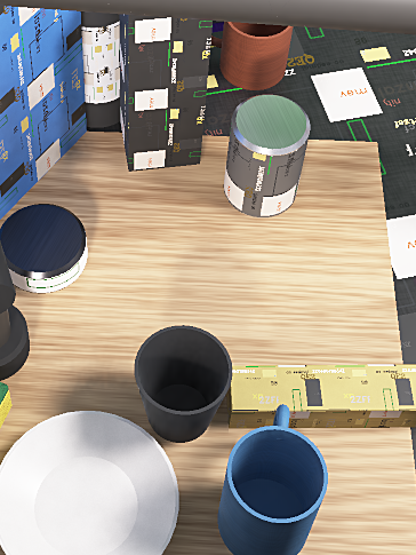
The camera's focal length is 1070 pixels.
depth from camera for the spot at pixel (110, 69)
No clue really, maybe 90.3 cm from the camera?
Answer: 105.6 cm
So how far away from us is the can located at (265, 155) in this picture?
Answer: 98.9 cm
